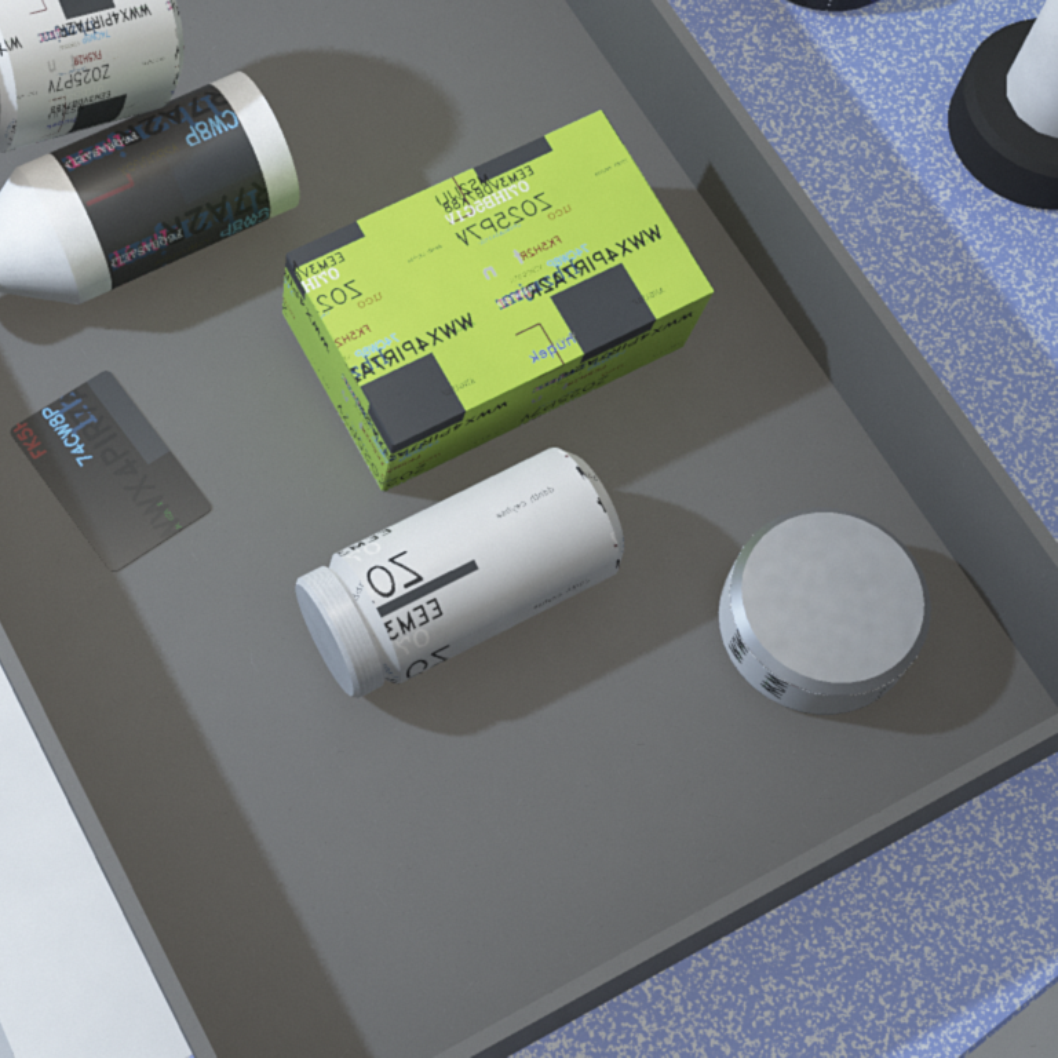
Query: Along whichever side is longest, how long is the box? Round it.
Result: ~0.17 m
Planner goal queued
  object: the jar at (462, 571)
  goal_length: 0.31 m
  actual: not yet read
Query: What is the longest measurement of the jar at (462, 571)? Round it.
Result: ~0.14 m
